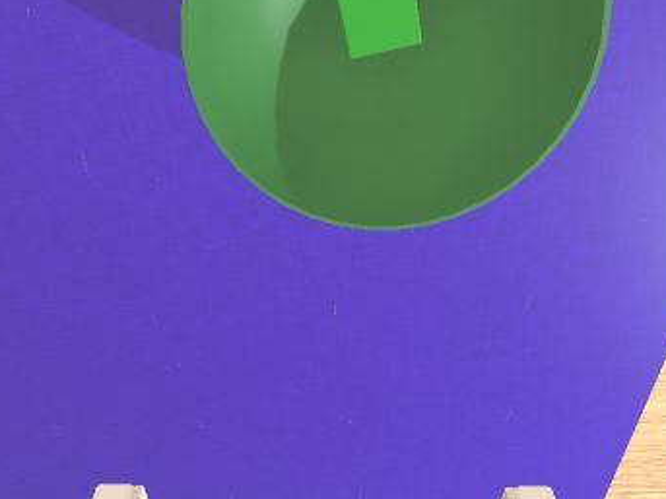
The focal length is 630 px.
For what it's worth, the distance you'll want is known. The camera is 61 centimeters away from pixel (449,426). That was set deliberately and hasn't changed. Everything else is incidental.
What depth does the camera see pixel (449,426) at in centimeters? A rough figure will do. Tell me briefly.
According to the information above, 61 centimeters.
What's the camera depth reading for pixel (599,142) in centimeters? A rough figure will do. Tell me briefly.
The camera is 41 centimeters from pixel (599,142).
